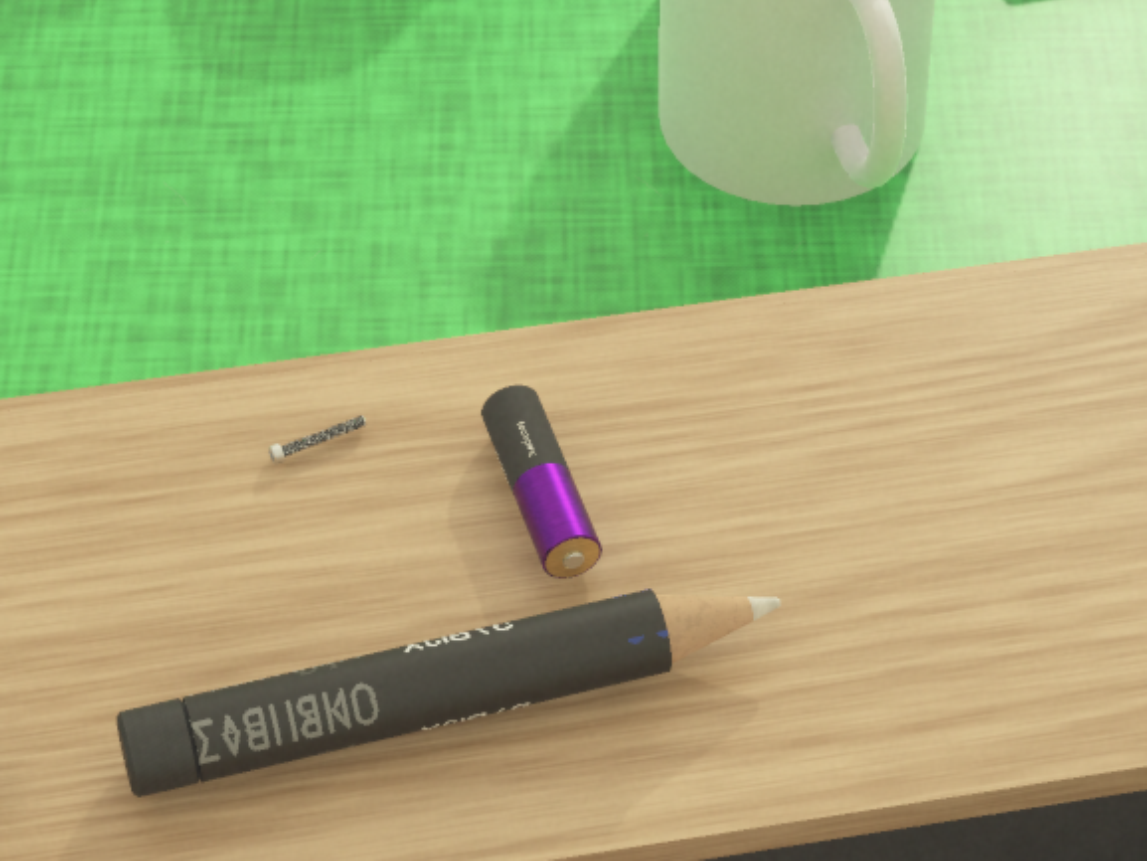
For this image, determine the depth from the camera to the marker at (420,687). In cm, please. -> Approx. 77.7 cm
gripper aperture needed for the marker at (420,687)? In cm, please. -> Approx. 1.9 cm
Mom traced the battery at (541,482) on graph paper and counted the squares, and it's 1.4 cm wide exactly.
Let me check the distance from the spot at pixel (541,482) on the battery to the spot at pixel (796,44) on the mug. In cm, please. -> Approx. 31.4 cm
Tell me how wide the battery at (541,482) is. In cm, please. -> 1.4 cm
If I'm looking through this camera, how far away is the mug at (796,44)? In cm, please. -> Approx. 111.5 cm
